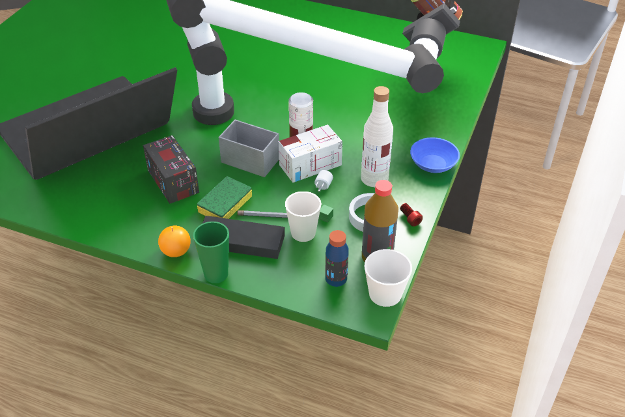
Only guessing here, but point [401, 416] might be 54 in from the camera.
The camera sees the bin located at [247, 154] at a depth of 65 in.
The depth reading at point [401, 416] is 83 in.
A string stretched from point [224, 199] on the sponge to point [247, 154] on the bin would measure 5 in.
